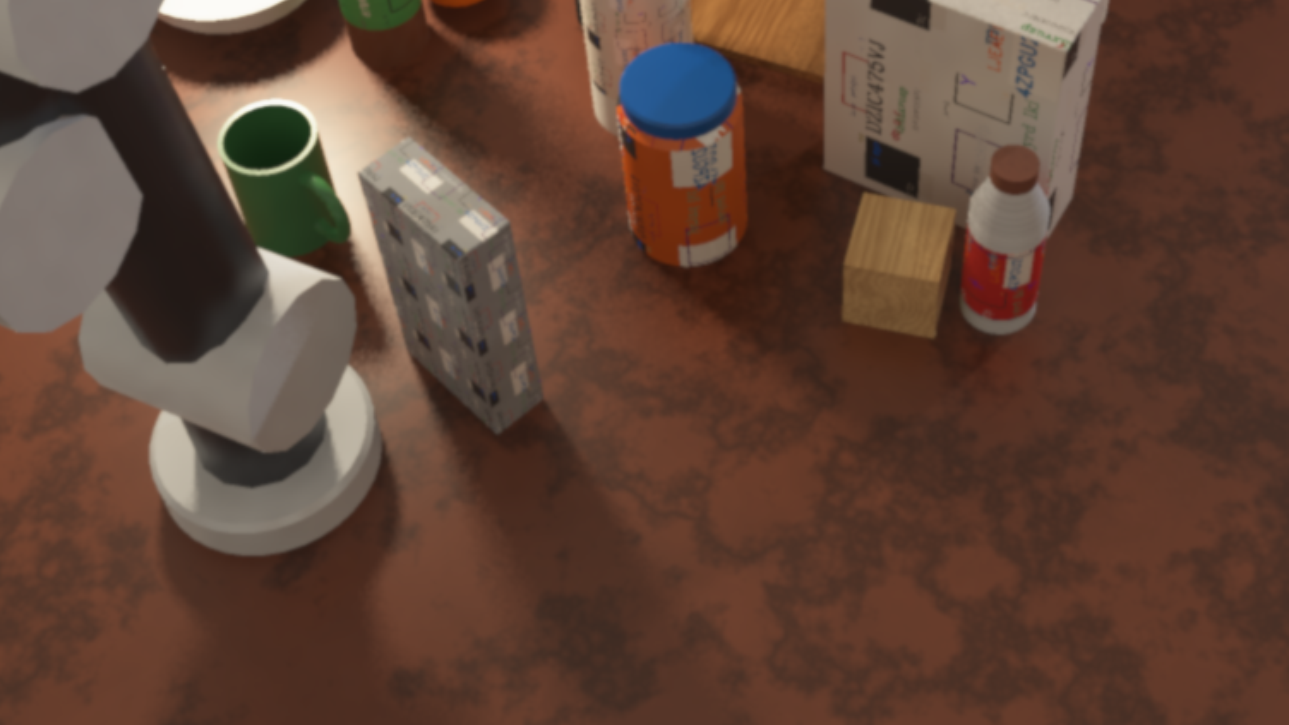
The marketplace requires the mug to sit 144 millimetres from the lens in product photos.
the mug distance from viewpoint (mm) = 1268
